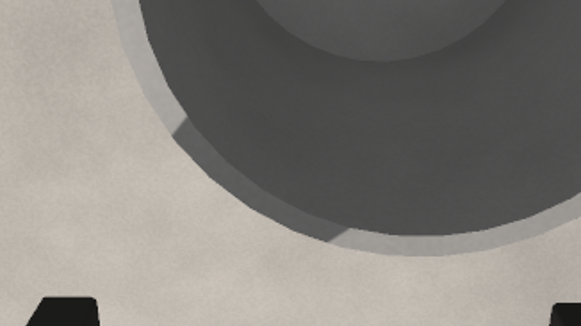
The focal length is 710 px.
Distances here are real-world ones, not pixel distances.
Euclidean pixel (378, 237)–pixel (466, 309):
4.2 inches
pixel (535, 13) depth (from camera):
5.1 inches
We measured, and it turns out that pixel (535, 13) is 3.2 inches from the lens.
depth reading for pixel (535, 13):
3.2 inches
